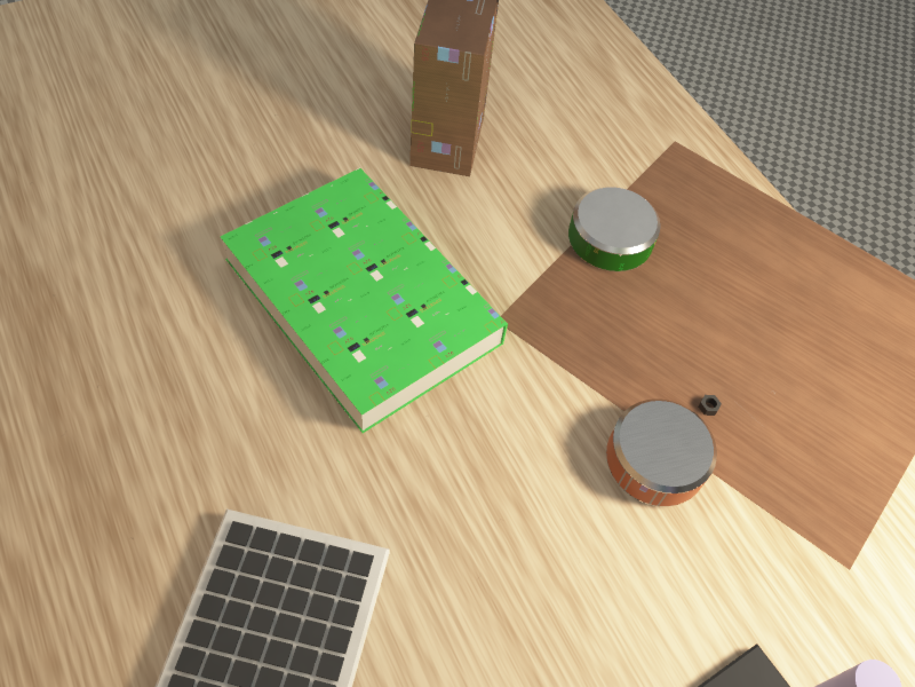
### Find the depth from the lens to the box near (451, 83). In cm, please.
It's about 79 centimeters away.

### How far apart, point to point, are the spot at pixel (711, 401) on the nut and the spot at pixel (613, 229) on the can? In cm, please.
About 19 centimeters.

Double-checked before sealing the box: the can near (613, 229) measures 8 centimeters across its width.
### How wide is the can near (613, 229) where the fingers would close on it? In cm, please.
8 centimeters wide.

